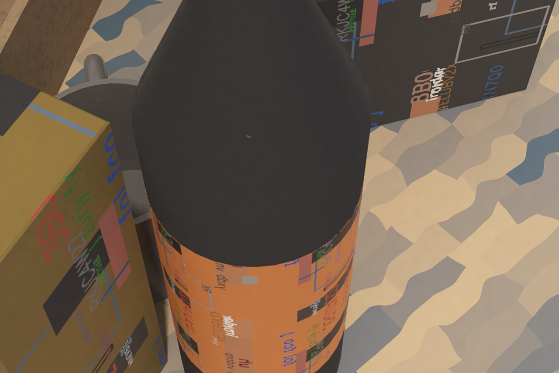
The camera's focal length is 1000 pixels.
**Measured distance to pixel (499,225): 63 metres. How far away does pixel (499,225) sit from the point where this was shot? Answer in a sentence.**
Roughly 0.509 metres. The 63 metres figure must have the wrong number or unit.

